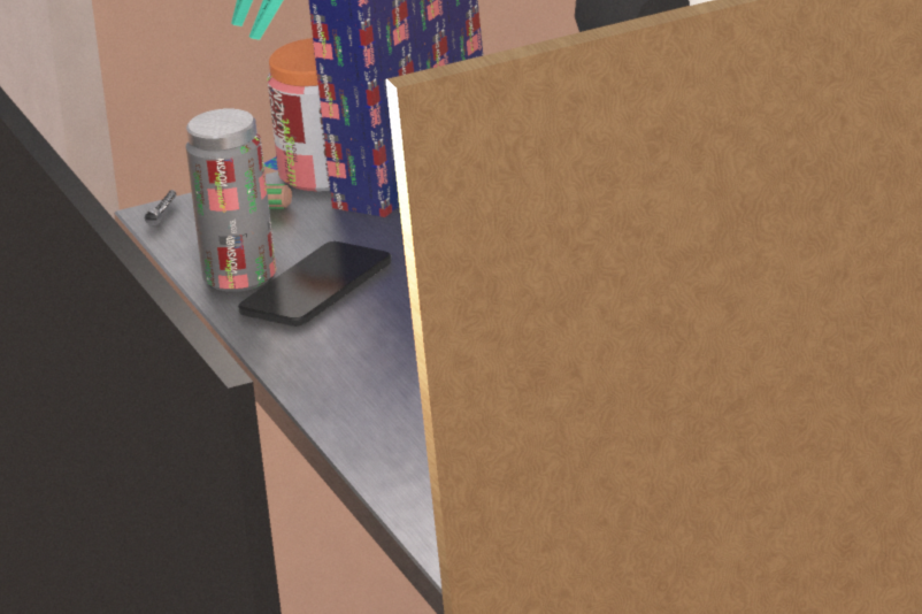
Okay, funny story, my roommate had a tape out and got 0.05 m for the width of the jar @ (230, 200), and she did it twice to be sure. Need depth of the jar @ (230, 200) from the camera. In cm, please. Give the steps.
Actual span = 5.0 cm (as stated)
Opposite edges: (194, 204), (267, 195)
Span in the image = sqrt((267 - 194)^2 + (204 - 195)^2) = 74 px
Focal length: about 5330 px
Distance = focal length * actual span / span in the image = 5330 * 5.0 / 74 = 360.1 cm
